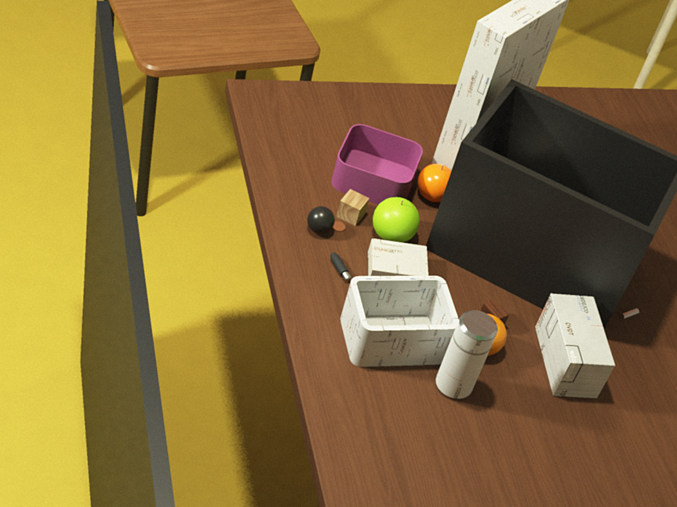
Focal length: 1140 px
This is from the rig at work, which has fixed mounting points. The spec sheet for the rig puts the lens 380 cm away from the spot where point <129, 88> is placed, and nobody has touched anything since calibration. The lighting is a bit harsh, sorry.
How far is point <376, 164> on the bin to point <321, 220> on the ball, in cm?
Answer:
26 cm
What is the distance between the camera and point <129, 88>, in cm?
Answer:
380 cm
